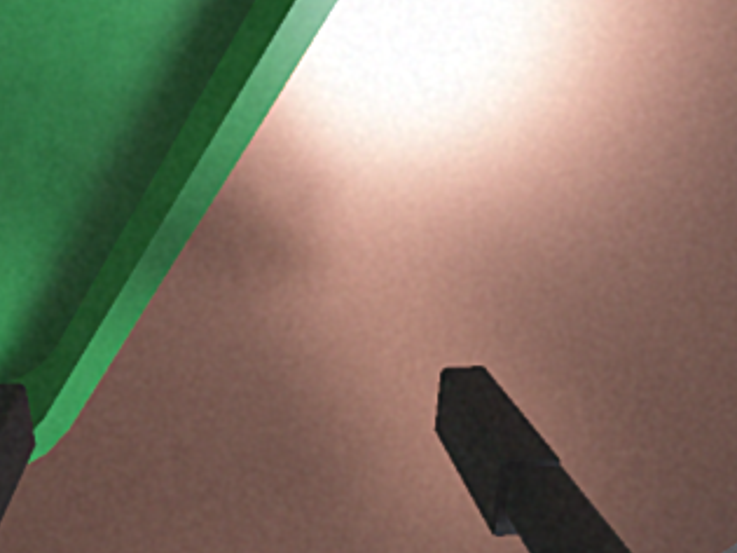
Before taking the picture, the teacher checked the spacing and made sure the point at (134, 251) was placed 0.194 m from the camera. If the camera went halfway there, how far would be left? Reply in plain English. It works out to 0.097 m.
